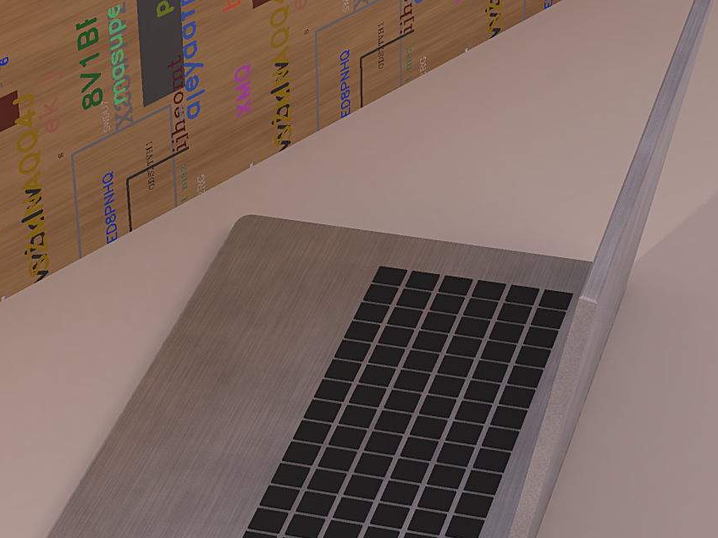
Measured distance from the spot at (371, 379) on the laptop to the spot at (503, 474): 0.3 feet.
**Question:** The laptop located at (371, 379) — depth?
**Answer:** That's 4 feet.

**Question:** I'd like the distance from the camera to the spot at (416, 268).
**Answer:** 4.3 feet.

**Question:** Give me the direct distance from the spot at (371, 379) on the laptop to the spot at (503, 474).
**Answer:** 0.3 feet

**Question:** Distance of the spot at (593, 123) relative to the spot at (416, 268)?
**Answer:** 0.6 feet

